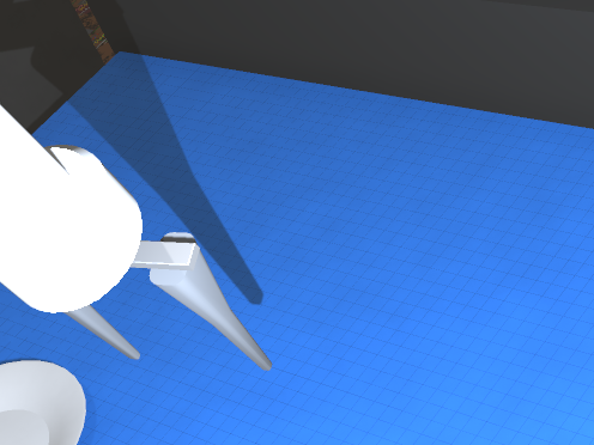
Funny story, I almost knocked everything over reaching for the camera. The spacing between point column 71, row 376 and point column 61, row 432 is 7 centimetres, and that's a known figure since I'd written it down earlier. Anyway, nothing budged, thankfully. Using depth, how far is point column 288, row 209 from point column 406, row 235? about 17.6 centimetres
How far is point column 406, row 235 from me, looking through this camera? about 170.2 centimetres
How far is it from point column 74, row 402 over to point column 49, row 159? about 81.9 centimetres
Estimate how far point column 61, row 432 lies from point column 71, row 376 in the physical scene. 7 centimetres
